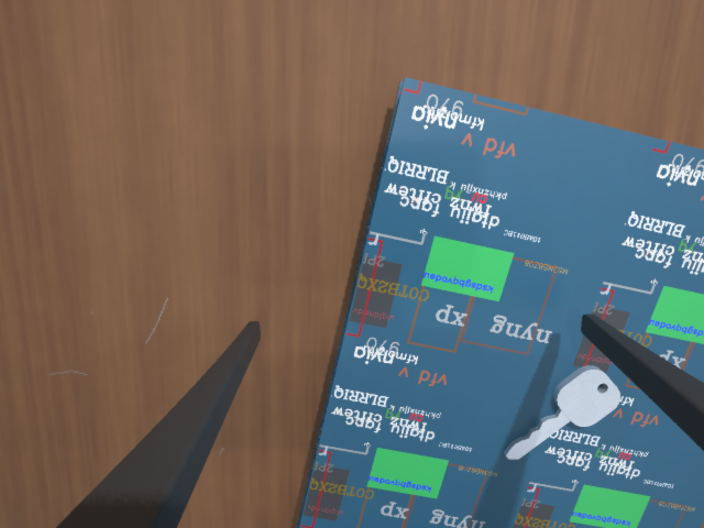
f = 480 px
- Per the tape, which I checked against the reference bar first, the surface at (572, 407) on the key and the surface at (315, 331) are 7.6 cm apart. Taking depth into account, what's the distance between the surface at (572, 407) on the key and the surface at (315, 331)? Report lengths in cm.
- 7.6 cm
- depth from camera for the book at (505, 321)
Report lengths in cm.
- 13 cm
